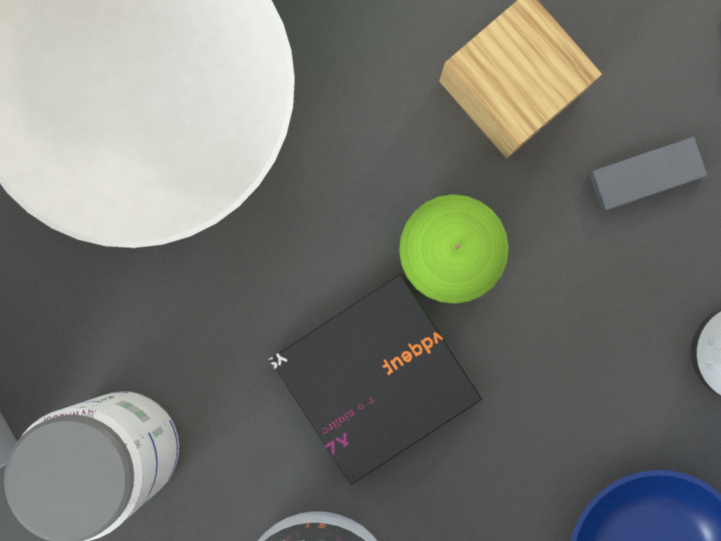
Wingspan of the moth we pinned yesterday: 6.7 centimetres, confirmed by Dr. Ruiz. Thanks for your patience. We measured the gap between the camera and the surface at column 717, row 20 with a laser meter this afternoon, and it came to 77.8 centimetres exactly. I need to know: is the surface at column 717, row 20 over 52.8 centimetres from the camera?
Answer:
yep
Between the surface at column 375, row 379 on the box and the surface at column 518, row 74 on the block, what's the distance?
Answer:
18.6 centimetres
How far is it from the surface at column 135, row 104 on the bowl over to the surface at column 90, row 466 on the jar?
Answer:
24.1 centimetres
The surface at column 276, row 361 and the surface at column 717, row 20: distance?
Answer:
32.5 centimetres
